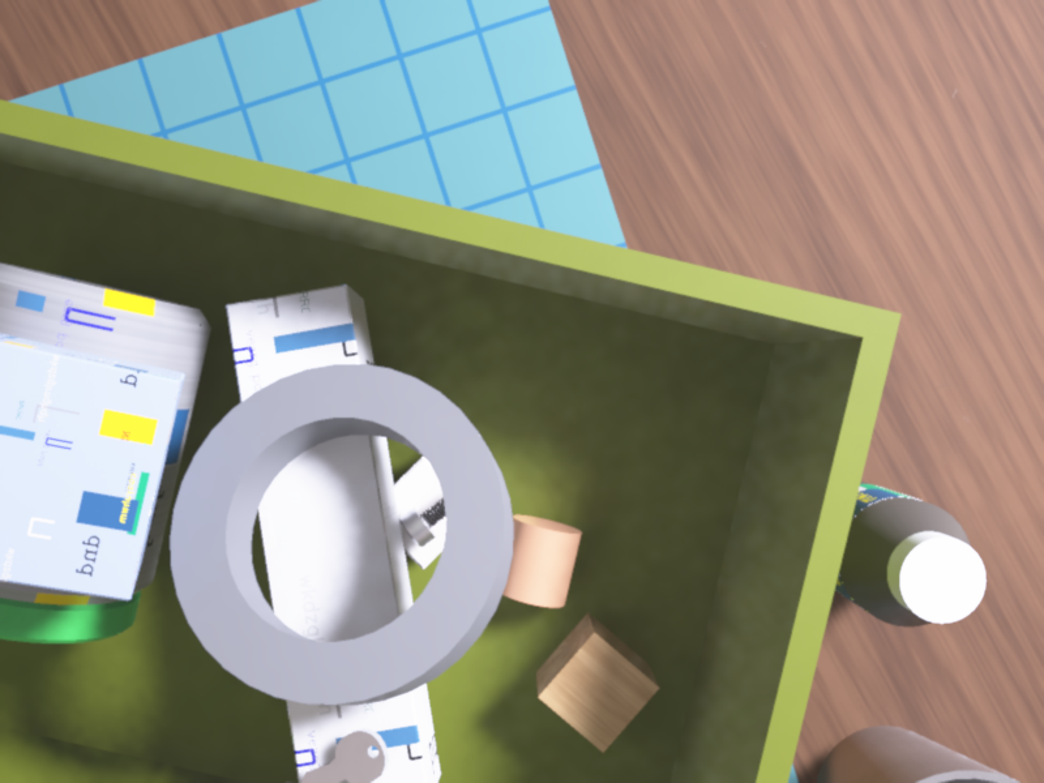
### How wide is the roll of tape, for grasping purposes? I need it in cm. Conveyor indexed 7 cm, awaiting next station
Around 12 cm

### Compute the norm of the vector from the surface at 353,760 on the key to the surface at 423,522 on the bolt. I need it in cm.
Around 9 cm

